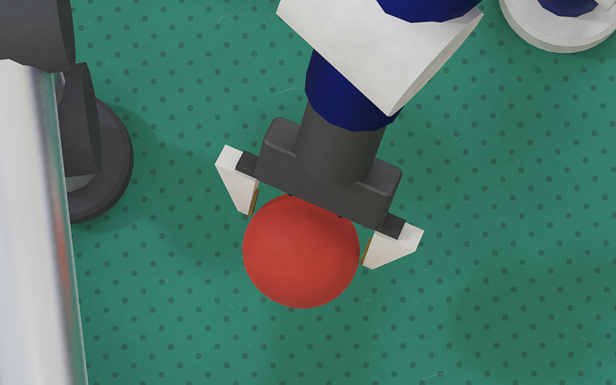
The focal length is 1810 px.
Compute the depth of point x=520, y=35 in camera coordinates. 4.6 feet
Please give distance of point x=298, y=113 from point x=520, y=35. 0.6 feet
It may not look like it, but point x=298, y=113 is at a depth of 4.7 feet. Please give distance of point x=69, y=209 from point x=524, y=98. 1.2 feet
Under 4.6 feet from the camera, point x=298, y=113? No
